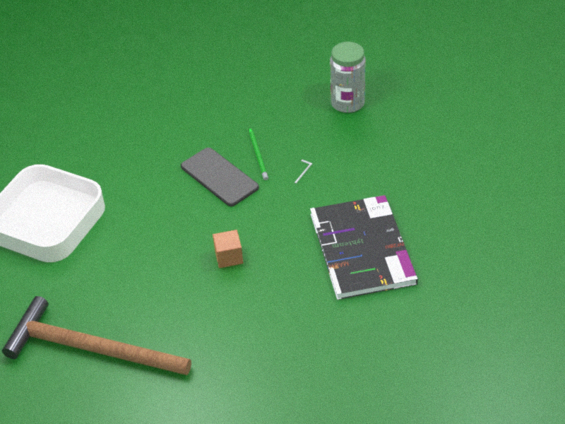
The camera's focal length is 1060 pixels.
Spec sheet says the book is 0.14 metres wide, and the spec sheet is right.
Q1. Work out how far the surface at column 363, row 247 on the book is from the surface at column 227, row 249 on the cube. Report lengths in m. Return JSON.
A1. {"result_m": 0.23}

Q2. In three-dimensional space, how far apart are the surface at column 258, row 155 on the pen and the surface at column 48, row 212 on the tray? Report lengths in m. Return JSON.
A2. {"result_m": 0.4}

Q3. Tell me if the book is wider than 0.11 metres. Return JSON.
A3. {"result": true}

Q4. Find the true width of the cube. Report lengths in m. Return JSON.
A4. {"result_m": 0.05}

